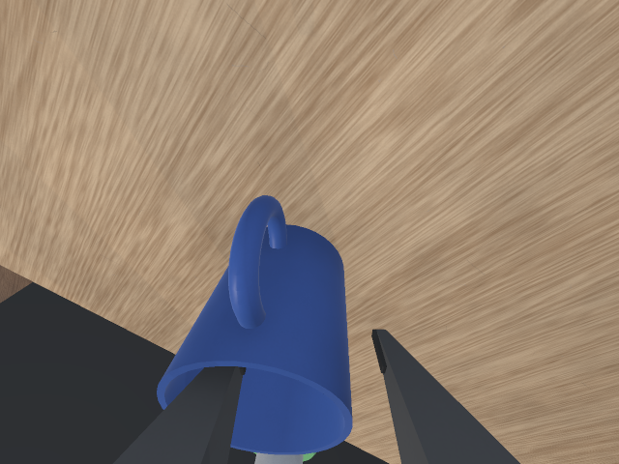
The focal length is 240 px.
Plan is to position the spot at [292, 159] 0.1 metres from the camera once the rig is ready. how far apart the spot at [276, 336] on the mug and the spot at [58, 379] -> It comes to 0.551 metres.
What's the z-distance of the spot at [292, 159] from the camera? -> I'd estimate 0.13 metres.
